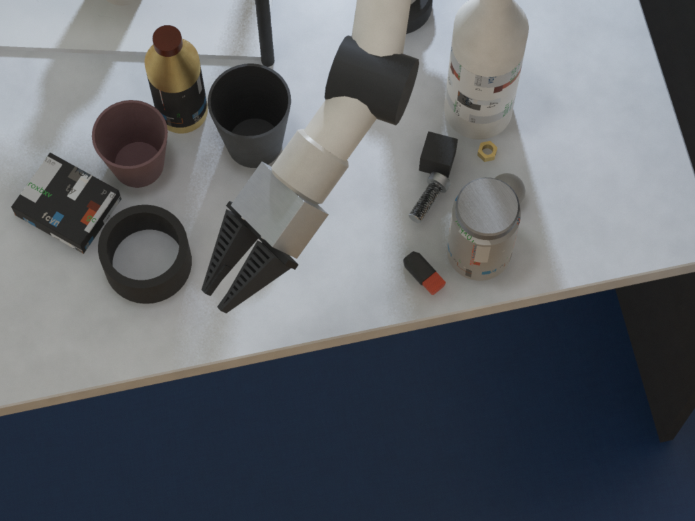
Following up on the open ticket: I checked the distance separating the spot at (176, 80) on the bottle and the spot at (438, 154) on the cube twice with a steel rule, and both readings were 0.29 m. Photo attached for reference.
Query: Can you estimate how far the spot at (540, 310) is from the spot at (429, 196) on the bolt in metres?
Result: 0.84 m
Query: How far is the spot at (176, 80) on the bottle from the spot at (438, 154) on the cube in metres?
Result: 0.29 m
